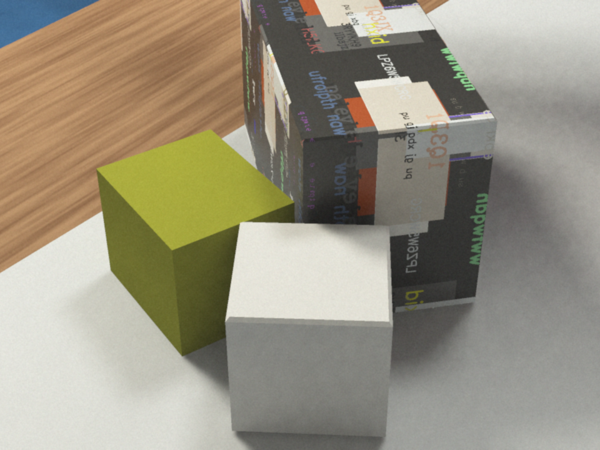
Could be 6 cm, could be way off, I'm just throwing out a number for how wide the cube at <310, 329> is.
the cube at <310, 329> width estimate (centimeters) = 4.8
